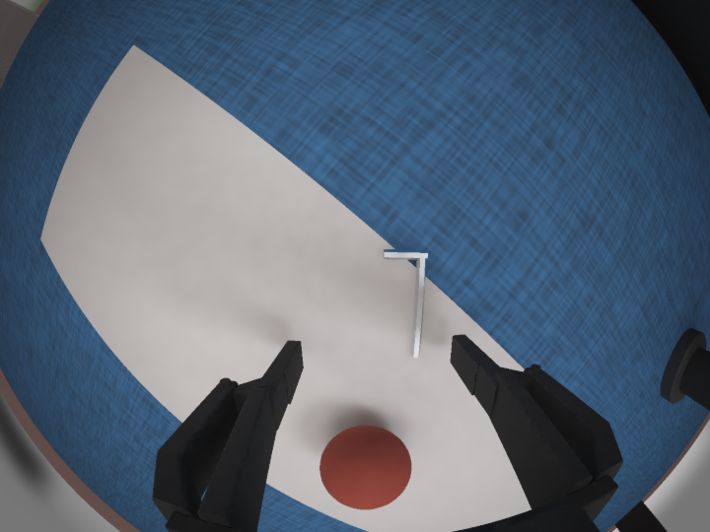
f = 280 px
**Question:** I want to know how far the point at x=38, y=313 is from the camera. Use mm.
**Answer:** ~178 mm.

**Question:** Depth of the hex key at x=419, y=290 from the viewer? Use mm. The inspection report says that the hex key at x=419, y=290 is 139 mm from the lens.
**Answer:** 139 mm.

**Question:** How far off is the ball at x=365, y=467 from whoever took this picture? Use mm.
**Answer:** ~113 mm.

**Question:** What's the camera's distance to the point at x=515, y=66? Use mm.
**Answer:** ~123 mm.

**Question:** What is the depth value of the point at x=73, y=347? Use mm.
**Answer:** ~164 mm.

